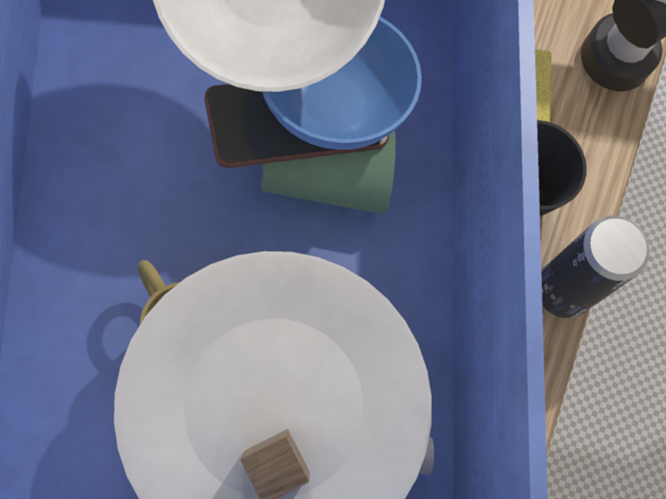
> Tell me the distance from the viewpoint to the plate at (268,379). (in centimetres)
82.3
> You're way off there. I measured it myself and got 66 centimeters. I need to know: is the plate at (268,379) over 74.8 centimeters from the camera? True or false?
false
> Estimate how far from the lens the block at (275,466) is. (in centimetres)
62.6
